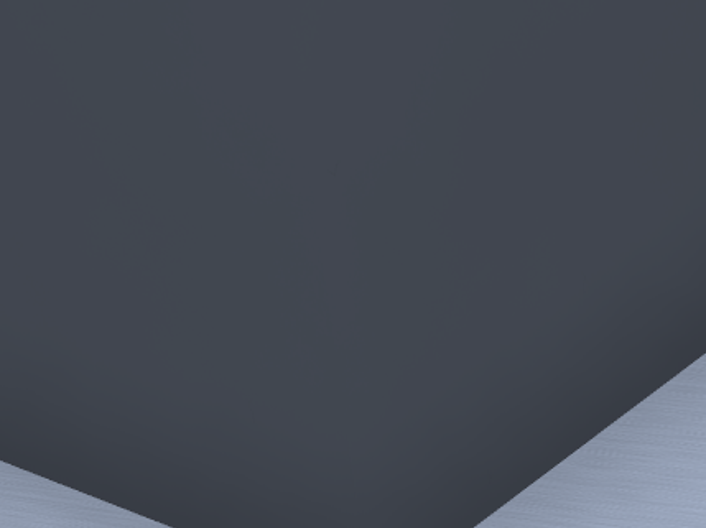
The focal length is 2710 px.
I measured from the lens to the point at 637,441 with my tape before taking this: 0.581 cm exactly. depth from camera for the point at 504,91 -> 0.534 m
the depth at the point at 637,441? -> I think there's been a mix-up: it looks like 0.581 m, not 0.581 cm.
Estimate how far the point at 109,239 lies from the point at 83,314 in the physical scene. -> 0.024 m
